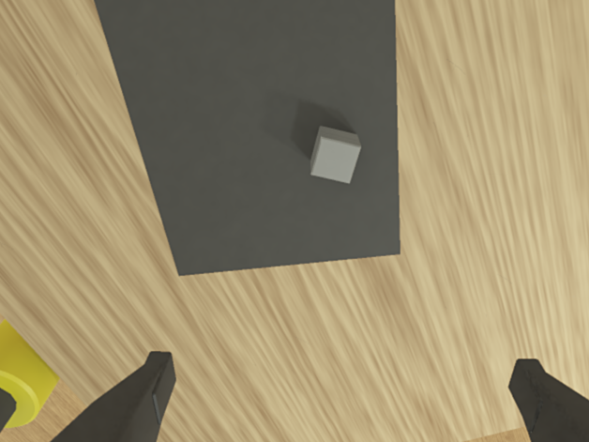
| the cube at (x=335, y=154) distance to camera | 31.3cm. |
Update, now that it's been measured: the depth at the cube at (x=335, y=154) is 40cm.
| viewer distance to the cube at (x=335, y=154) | 40cm. |
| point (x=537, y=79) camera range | 40cm. |
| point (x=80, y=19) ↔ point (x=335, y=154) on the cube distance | 25.6cm. |
